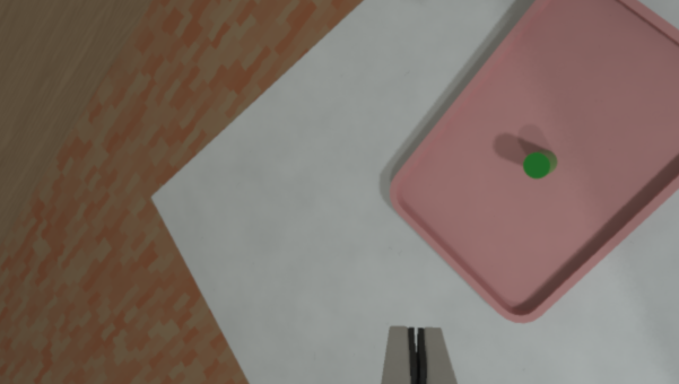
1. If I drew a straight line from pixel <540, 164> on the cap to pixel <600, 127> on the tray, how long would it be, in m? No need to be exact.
0.05
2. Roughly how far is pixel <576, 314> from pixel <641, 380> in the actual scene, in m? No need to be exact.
0.06
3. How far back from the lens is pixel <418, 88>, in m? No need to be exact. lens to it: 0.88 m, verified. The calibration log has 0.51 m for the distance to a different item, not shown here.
0.88
